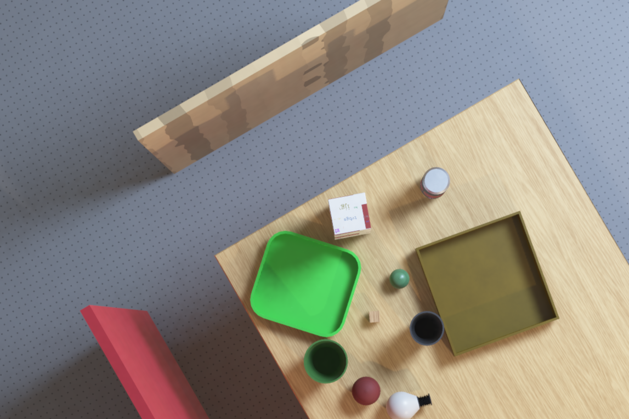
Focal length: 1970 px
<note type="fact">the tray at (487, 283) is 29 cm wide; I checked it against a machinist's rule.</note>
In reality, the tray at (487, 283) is 29 cm wide.
